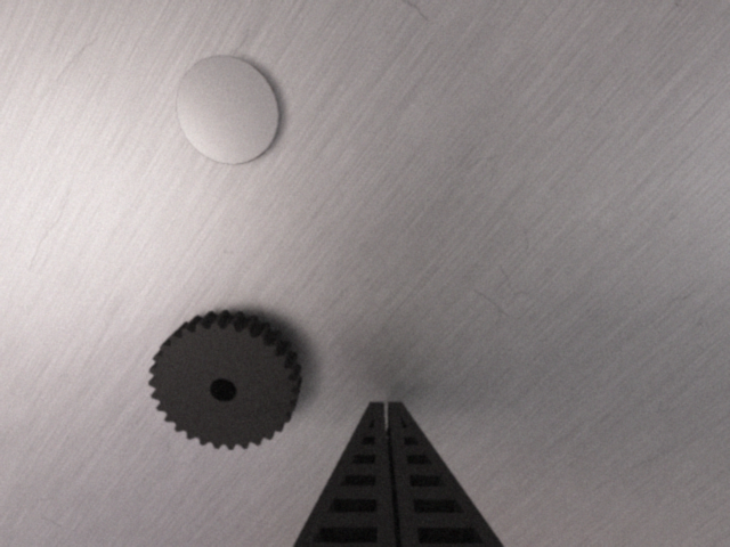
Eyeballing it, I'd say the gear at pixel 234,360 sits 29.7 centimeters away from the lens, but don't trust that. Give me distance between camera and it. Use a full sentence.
The gear at pixel 234,360 has a depth from the camera of 10.7 centimeters.
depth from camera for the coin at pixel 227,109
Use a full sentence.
The z-distance from the camera to the coin at pixel 227,109 is 9.3 centimeters.
